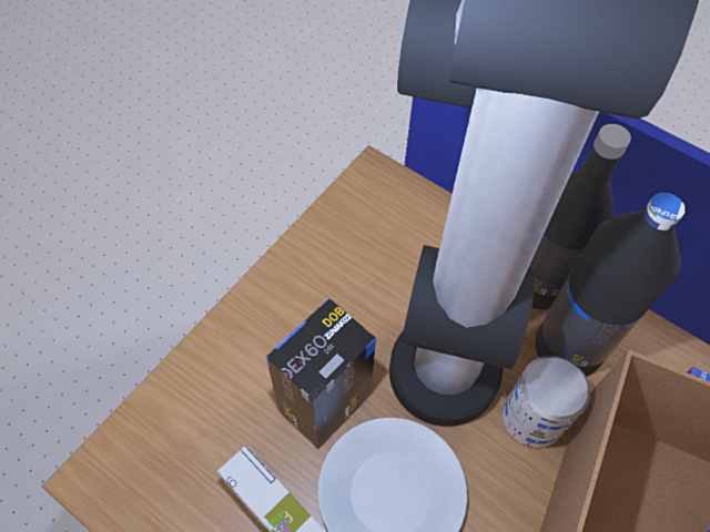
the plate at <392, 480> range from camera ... 31.6 inches.
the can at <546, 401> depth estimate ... 29.2 inches.
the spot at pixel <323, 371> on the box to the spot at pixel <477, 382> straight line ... 9.1 inches.
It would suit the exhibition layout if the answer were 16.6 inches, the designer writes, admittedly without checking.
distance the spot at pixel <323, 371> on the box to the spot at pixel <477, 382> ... 9.1 inches.
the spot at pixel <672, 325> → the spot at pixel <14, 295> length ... 58.3 inches.
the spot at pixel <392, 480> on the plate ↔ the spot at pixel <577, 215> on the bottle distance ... 14.2 inches.
